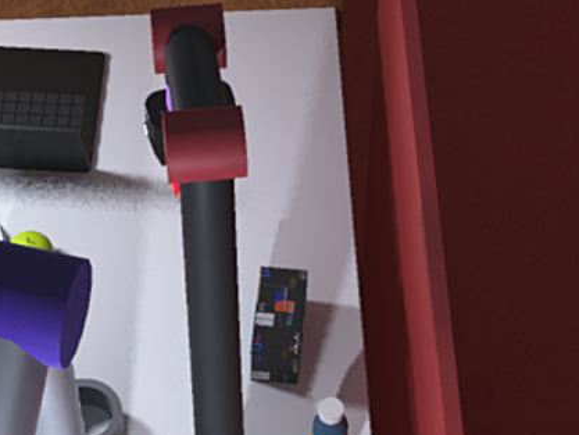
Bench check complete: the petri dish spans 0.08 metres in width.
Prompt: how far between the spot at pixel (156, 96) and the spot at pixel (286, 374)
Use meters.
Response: About 0.5 metres.

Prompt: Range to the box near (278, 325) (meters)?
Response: Its depth is about 2.98 metres.

